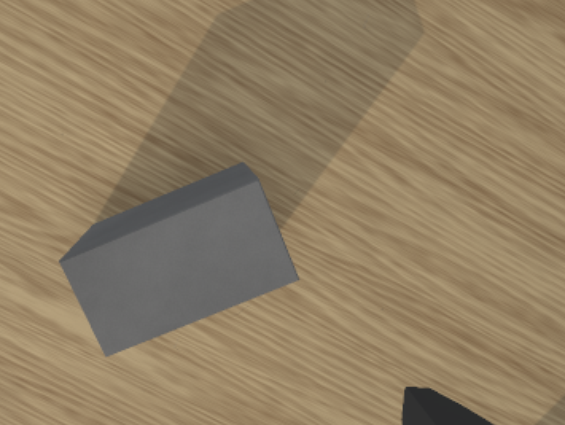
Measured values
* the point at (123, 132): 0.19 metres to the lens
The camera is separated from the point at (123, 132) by 0.19 metres.
